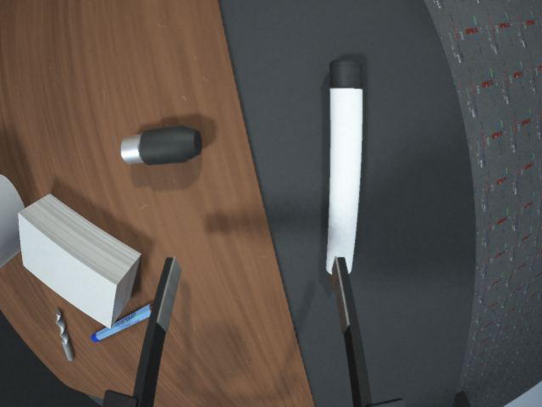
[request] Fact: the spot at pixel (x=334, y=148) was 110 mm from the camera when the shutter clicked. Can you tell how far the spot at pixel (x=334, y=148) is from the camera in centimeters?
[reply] 11cm
